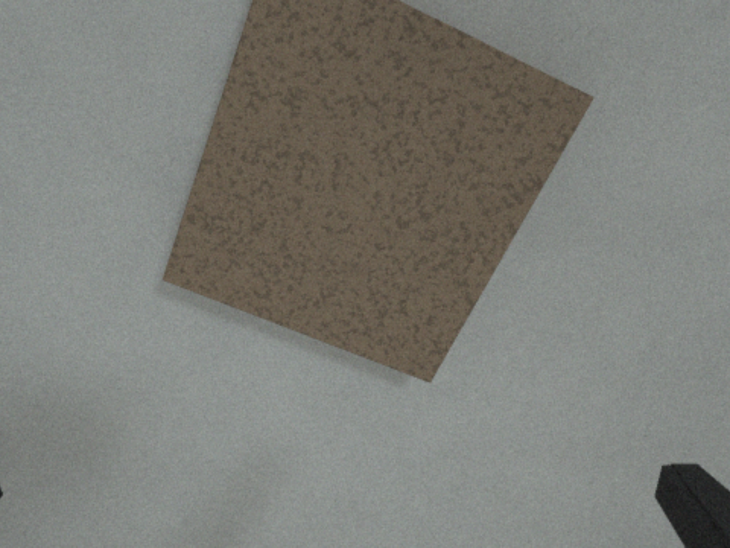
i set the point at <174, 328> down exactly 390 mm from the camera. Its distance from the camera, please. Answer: 390 mm
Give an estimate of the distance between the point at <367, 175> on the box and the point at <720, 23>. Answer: 221 mm
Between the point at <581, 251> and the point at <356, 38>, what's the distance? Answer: 202 mm
